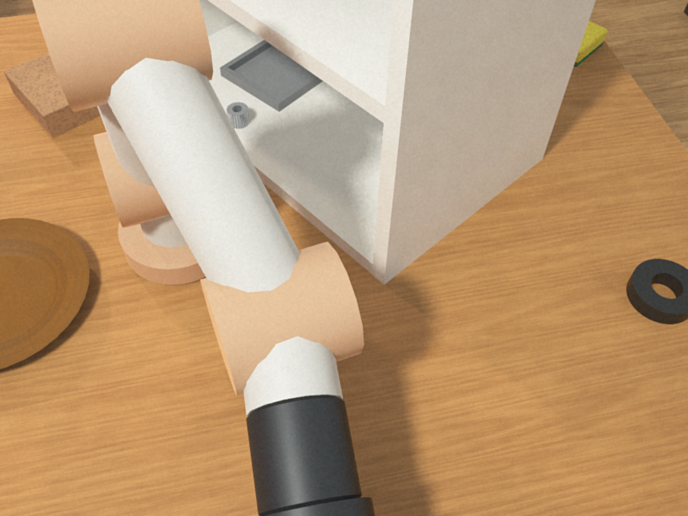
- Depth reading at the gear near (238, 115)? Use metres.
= 0.83
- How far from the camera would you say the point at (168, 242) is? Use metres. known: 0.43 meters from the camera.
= 0.43
